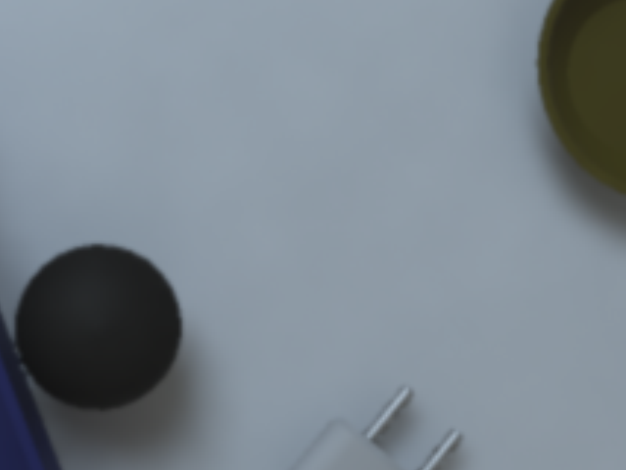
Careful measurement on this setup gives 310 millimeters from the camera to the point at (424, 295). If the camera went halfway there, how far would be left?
155 millimeters

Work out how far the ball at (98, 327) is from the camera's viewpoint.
249 millimeters

